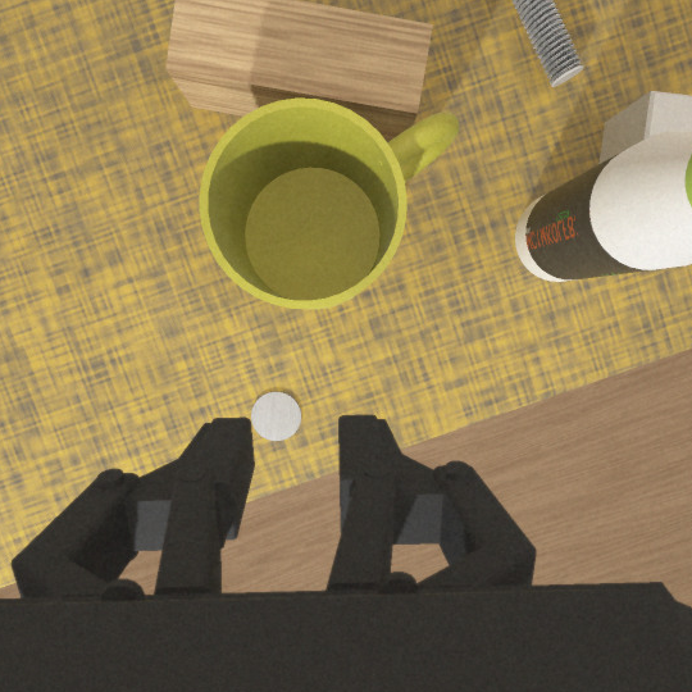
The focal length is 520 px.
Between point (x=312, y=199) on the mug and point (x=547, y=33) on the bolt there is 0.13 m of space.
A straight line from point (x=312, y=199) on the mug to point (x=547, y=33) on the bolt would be 0.13 m long.
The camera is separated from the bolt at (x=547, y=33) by 0.237 m.
